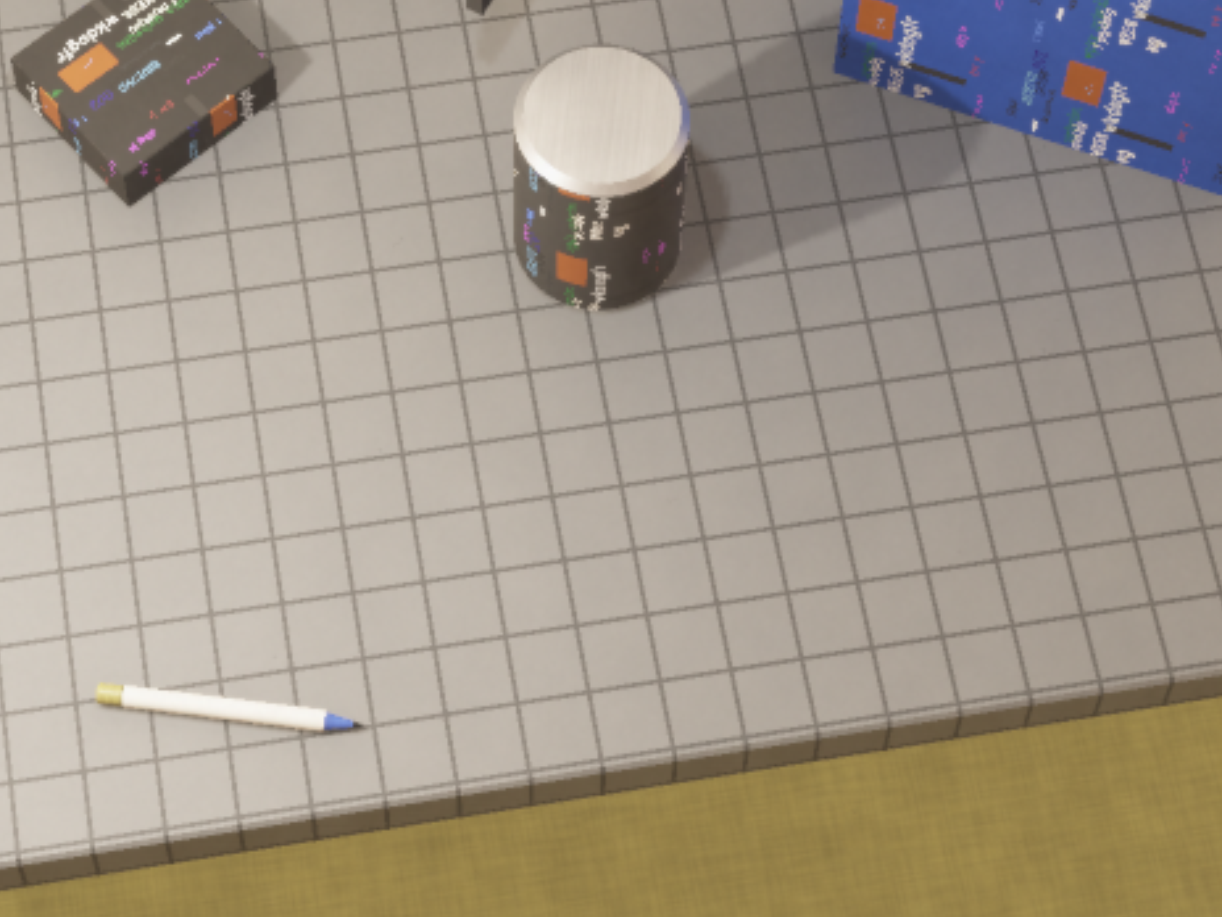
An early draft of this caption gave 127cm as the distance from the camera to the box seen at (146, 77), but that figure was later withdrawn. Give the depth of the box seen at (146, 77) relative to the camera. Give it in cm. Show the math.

Real size ≈ 9.0 cm
Edges: (63, 137), (224, 18)
Apparent size = sqrt((224 - 63)^2 + (137 - 18)^2) = 200 px
Focal length ≈ 3890 px
Depth = focal length * real size / apparent size = 3890 * 9.0 / 200 = 175.1 cm
